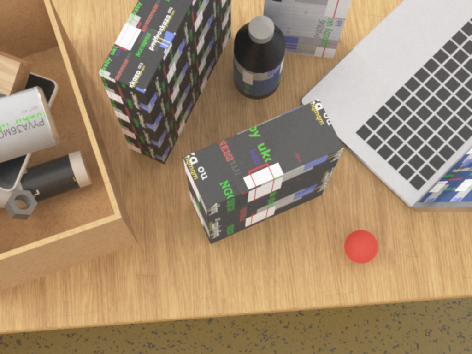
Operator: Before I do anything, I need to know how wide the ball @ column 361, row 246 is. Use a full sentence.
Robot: The physical width of the ball @ column 361, row 246 comes out to 0.042 m.
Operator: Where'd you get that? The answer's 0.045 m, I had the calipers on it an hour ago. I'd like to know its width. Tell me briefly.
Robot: Width-wise, the ball @ column 361, row 246 comes in at 0.045 m.
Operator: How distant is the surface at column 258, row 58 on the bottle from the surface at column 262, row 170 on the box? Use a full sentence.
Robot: Measured in 3D, the distance from the surface at column 262, row 170 on the box to the surface at column 258, row 58 on the bottle is 0.205 m.
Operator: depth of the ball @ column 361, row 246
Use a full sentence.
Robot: Seen from the camera, the ball @ column 361, row 246 lies at a depth of 1.144 m.
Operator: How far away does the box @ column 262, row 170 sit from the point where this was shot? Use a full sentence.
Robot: Measured from the camera, the box @ column 262, row 170 is 0.967 m away.
